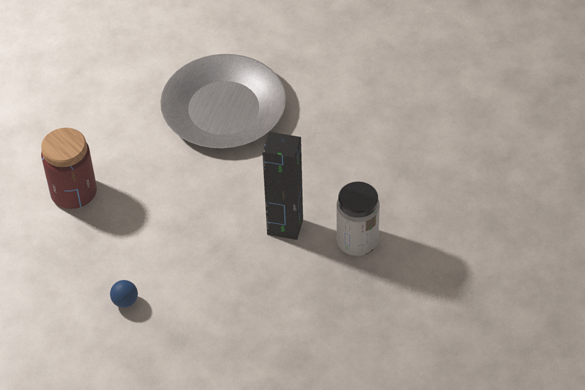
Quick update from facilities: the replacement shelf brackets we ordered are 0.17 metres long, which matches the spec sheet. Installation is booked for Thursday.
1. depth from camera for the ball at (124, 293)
2.17 metres.
